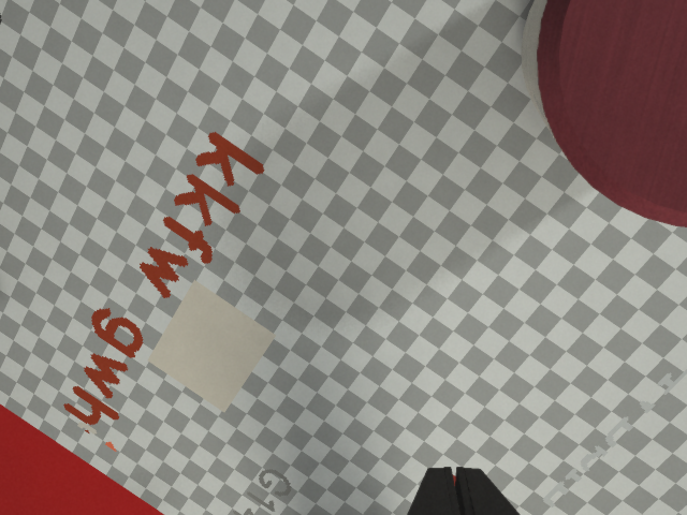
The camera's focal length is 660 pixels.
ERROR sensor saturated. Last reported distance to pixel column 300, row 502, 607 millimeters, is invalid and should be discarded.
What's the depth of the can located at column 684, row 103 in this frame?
~127 millimeters
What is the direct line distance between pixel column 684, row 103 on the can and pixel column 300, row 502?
~255 millimeters
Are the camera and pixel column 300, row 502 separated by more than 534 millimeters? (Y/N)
N
